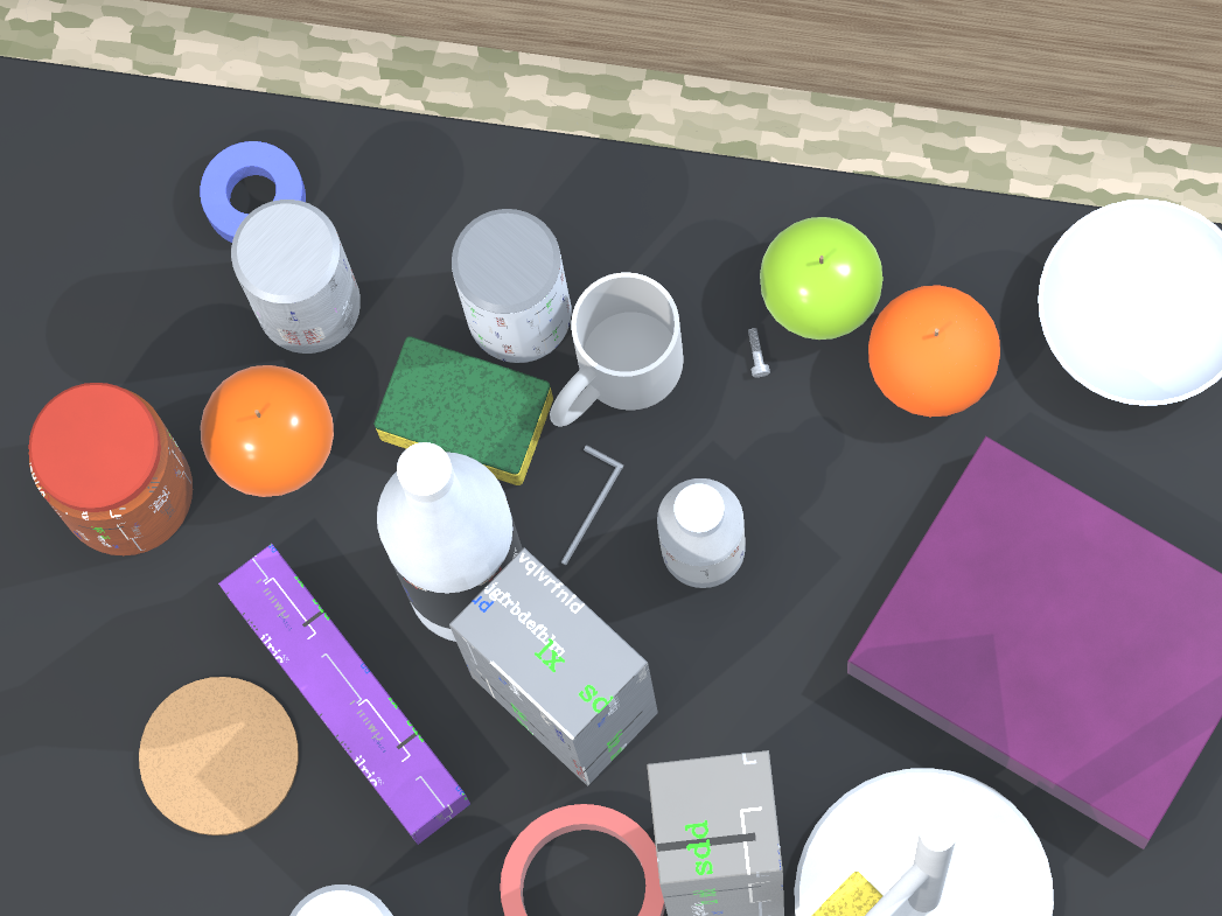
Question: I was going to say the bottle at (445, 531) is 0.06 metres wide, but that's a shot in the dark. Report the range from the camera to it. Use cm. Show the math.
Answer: Real span ≈ 8.4 cm
Opposite edges: (382, 493), (495, 575)
Span in the image = √((495 - 382)² + (575 - 493)²) = 140 px
Focal length ≈ 3950 px
Distance from the camera = focal length · real span / span in the image = 3950 · 8.4 / 140 = 237.0 cm
